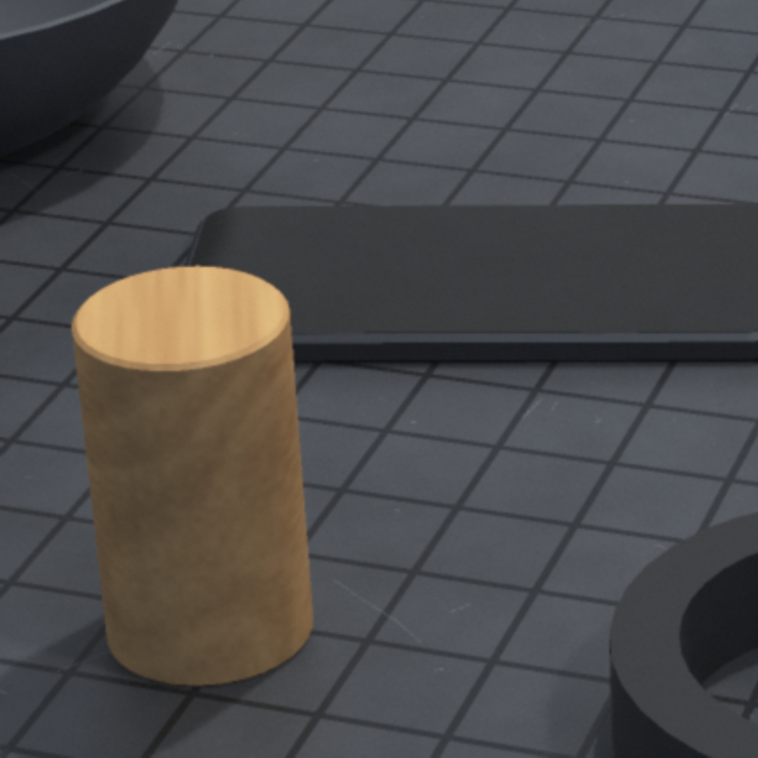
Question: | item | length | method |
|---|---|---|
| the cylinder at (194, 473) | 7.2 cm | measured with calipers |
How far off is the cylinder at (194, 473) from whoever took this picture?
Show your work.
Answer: Real span = 7.2 cm, as given
Edge pixels: (176, 267), (211, 685)
Span in the image = √((211 - 176)² + (685 - 267)²) = 419 px
Focal length ≈ 3190 px
Depth = focal length × real span / span in the image = 3190 × 7.2 / 419 = 54.8 cm
